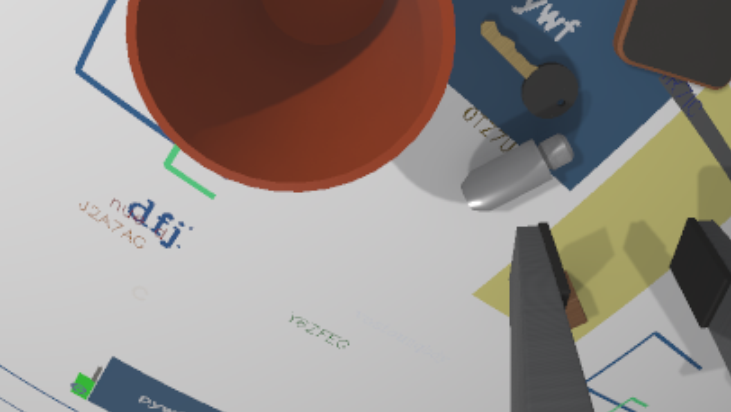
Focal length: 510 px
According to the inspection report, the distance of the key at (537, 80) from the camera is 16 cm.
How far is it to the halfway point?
It works out to 8 cm.

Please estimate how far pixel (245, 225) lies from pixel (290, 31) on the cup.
8 cm

